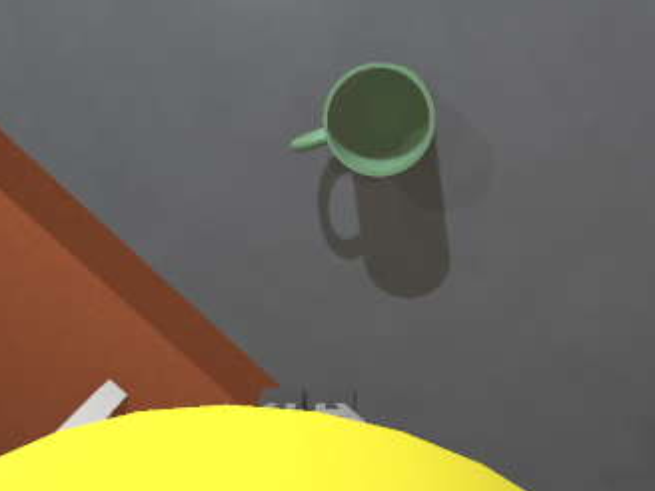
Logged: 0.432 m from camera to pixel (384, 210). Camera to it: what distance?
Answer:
0.432 m
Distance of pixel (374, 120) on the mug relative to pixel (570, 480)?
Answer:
0.521 m
